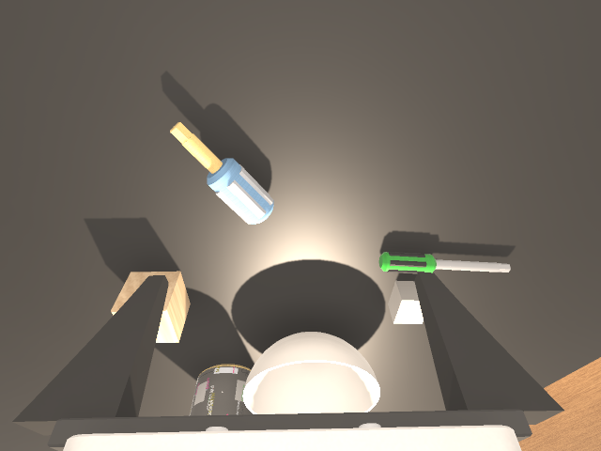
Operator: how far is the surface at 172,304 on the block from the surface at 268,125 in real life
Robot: Approximately 16.1 centimeters
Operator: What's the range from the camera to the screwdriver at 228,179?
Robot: Approximately 21.7 centimeters
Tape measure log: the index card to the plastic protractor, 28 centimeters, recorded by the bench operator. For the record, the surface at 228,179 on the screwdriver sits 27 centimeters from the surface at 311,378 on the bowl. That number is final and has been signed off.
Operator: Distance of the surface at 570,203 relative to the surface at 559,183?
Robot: Approximately 2.4 centimeters
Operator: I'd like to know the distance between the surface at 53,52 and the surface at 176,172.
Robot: Approximately 9.2 centimeters
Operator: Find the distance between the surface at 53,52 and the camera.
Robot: Approximately 19.4 centimeters
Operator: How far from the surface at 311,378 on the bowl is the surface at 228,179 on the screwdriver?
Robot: 27 centimeters
